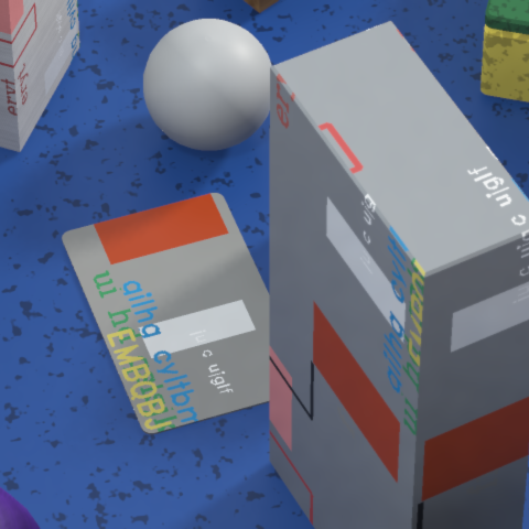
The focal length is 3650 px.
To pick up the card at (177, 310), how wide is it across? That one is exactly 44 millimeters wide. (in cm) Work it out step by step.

Actual span ≈ 4.4 cm (your figure)
There's nothing to calculate: the width is 4.4 cm.
